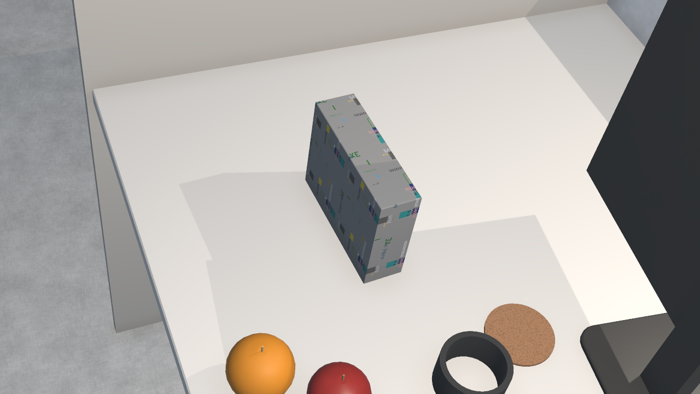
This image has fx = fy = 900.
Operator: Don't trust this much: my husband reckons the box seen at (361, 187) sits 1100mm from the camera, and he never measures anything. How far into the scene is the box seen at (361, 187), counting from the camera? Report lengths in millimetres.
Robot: The camera is 1129mm from the box seen at (361, 187).
